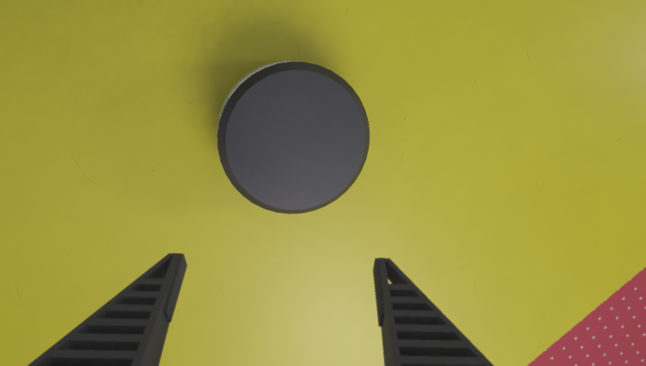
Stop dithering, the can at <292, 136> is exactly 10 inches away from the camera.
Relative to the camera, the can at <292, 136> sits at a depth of 10 inches.
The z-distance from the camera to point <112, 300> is 5 inches.
